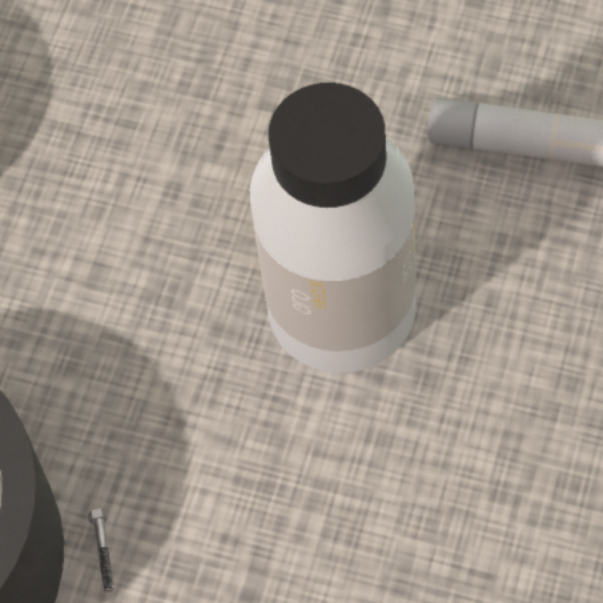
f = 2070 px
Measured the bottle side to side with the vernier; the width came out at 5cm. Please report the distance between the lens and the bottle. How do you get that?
Real size = 5.0 cm (your figure)
Endpoints: (255, 229), (415, 225)
Apparent size = sqrt((415 - 255)^2 + (229 - 225)^2) = 160 px
Depth = focal length * real size / apparent size = 2070 * 5.0 / 160 = 64.7 cm
